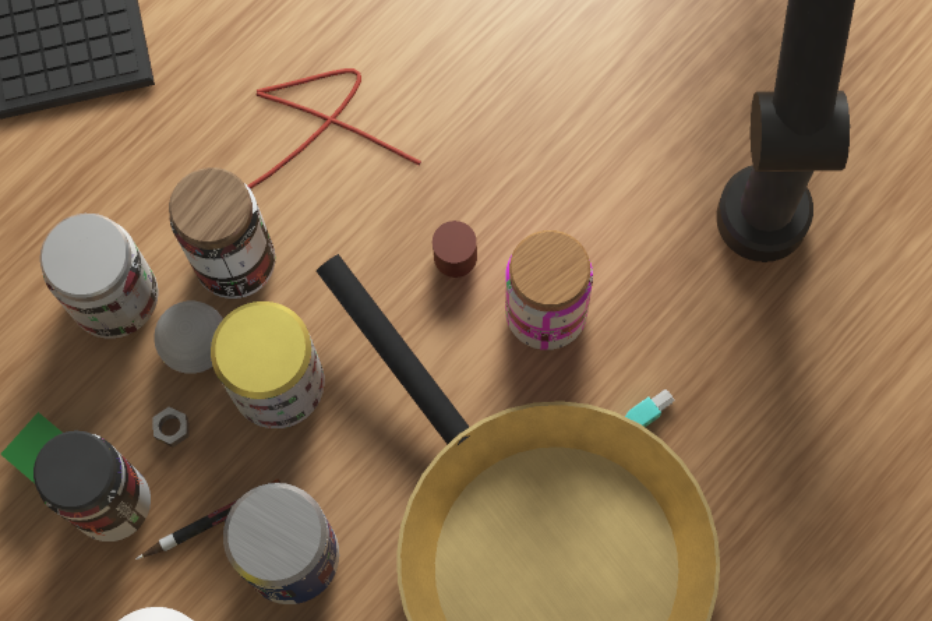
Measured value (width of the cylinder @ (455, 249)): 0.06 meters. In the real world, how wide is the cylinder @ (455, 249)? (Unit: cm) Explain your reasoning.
True span = 6.0 cm (given)
So the width is 6.0 cm.
